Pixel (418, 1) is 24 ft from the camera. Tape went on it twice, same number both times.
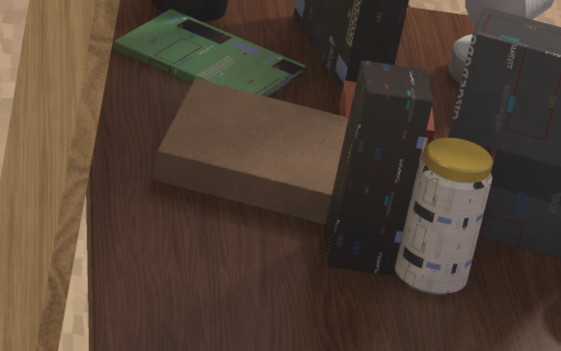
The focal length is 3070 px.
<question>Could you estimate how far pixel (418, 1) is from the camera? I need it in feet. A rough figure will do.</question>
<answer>24 ft</answer>
